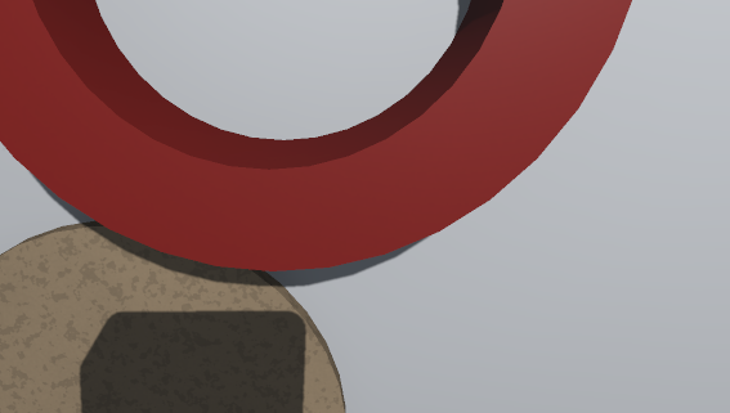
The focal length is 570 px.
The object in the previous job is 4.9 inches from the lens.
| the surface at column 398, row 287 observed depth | 5 inches |
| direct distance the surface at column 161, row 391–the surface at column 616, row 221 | 4 inches |
